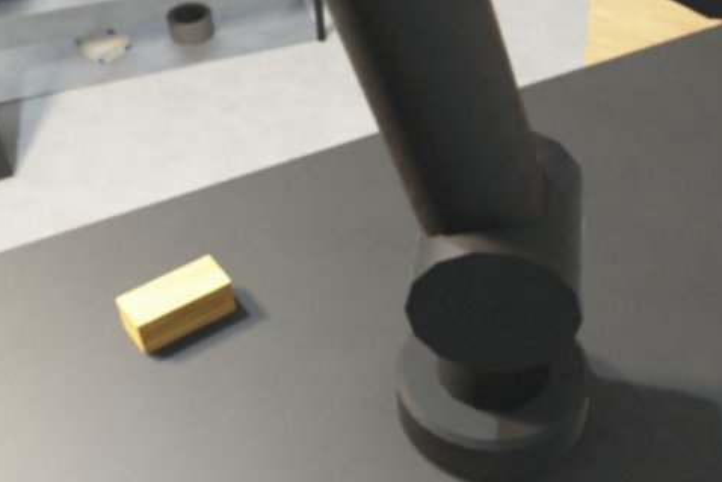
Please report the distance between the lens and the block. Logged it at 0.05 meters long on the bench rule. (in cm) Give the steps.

True size ≈ 5.0 cm (your figure)
Endpoints: (126, 328), (226, 278)
Size in pixels = √((226 − 126)² + (328 − 278)²) = 112 px
Focal length ≈ 1080 px
Depth = focal length × true size ÷ size in pixels = 1080 × 5.0 ÷ 112 = 48.2 cm
